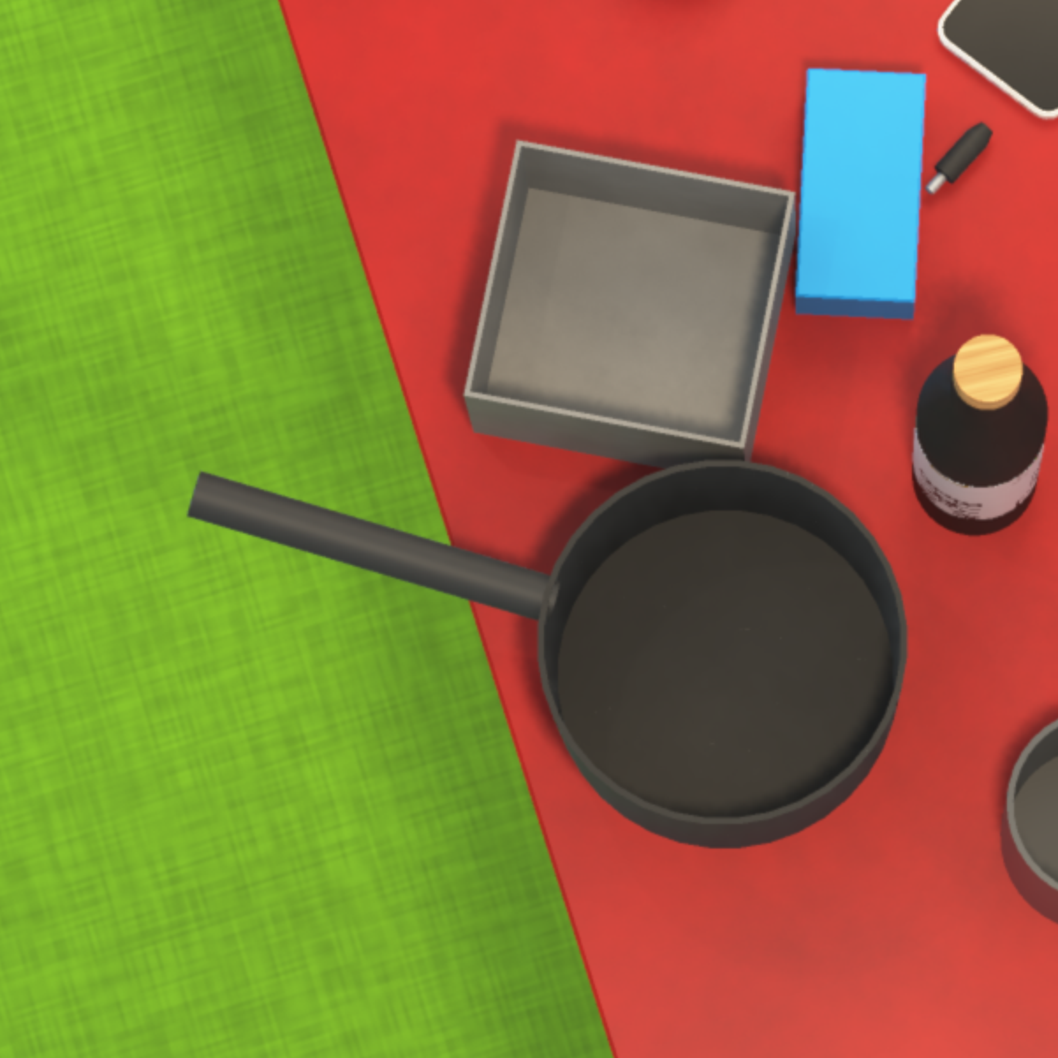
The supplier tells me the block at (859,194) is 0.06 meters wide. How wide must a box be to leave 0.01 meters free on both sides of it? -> Going by the figure you gave, it's 0.08 meters.
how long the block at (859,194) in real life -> 0.13 meters end to end.
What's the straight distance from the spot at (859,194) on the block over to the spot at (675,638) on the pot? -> It comes to 0.24 meters.
